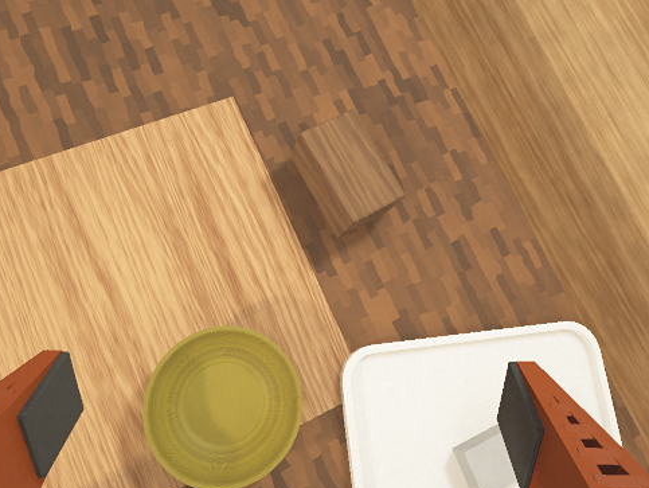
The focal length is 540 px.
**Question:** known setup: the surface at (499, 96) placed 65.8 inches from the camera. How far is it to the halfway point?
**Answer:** That would be 32.9 inches.

